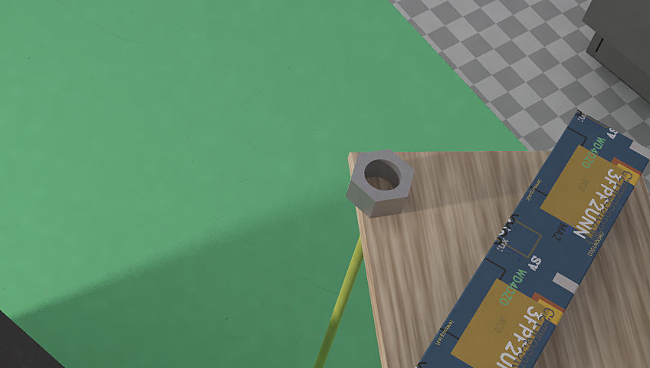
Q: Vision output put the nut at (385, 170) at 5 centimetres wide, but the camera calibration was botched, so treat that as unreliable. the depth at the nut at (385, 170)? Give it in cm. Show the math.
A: True span ≈ 3.2 cm
Edges: (352, 175), (409, 191)
Span in pixels = sqrt((409 - 352)^2 + (191 - 175)^2) = 59 px
Focal length ≈ 1300 px
Distance = focal length * true span / span in pixels = 1300 * 3.2 / 59 = 70.5 cm
